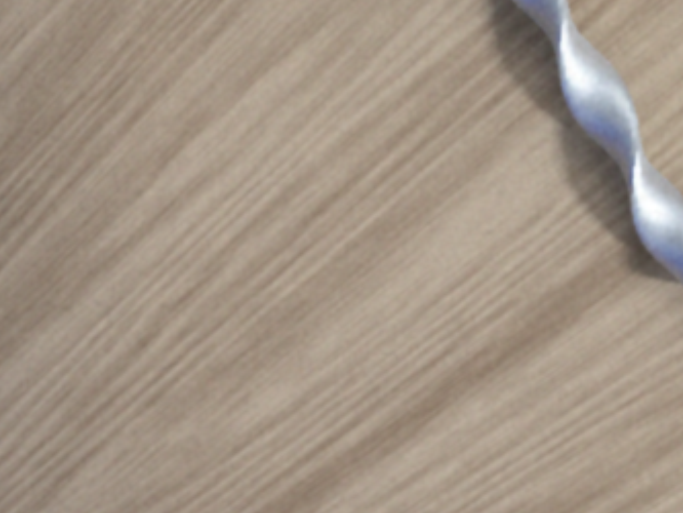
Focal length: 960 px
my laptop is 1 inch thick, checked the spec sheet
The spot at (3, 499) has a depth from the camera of 8 inches.
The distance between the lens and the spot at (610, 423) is 7 inches.
